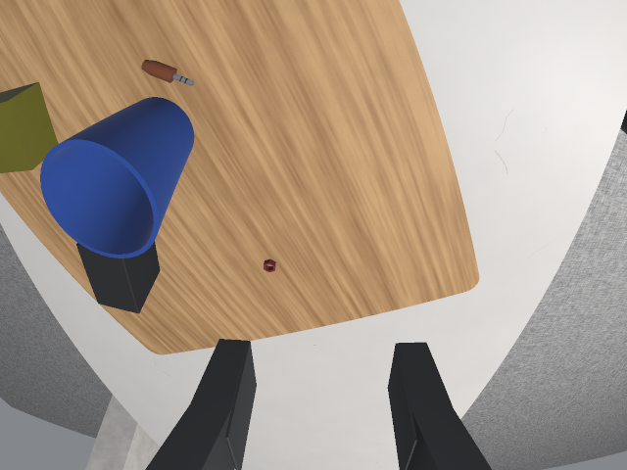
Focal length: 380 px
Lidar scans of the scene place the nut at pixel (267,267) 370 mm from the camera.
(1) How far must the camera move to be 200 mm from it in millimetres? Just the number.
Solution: 170
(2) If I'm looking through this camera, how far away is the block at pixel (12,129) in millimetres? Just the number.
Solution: 242
